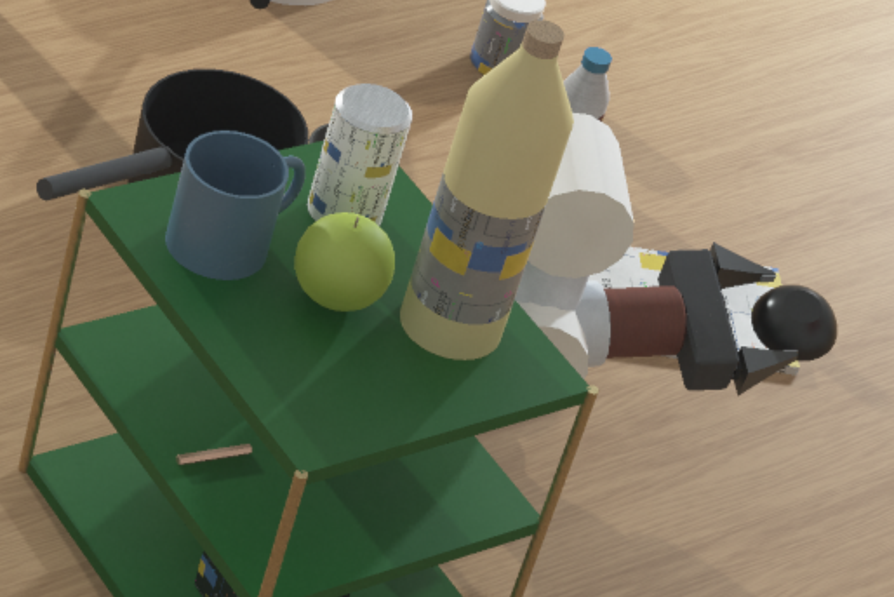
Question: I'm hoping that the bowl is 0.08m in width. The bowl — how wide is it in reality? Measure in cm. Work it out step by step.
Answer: Distance from the camera: about 309.8 cm
Edge pixels: (754, 304), (835, 336)
Apparent span = sqrt((835 - 754)^2 + (336 - 304)^2) = 87 px
Focal length: about 3220 px
Actual span = distance from the camera * apparent span / focal length = 309.8 * 87 / 3220 = 8.4 cm
